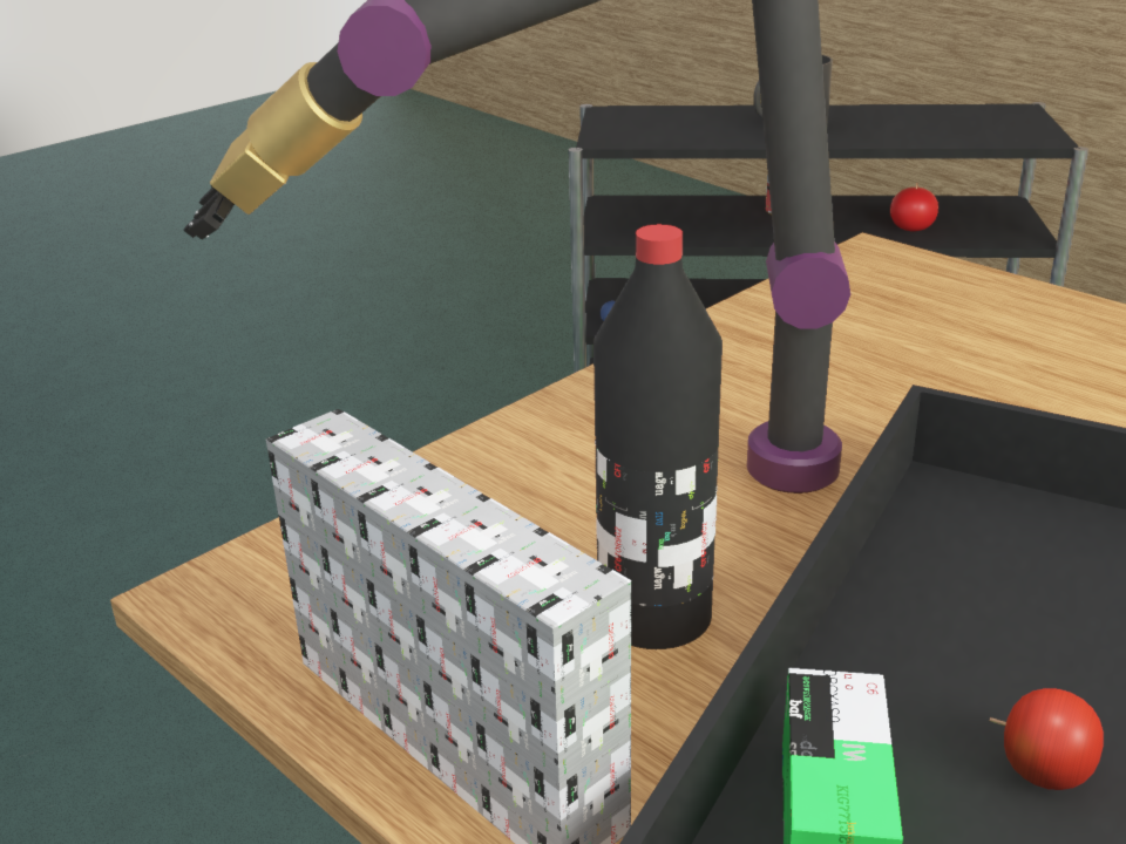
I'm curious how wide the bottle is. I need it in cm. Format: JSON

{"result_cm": 8.5}

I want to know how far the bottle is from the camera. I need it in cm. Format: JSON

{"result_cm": 83.4}

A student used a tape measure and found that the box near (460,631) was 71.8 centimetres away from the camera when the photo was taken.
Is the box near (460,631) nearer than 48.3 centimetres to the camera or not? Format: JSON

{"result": false}

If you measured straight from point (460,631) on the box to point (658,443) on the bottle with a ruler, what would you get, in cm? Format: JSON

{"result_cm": 20.1}

